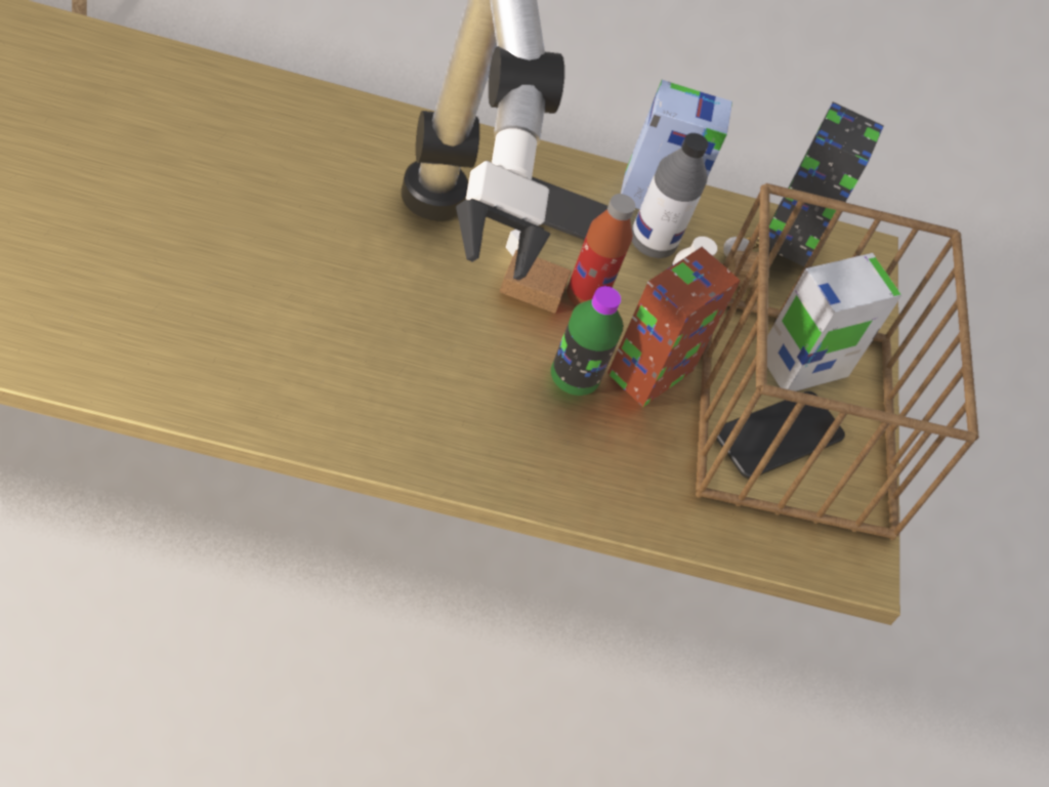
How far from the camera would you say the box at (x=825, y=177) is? approx. 1.9m
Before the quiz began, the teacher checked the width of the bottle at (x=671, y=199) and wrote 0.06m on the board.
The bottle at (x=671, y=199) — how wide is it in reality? 0.06m
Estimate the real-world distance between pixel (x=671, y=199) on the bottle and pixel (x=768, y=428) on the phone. approx. 0.3m
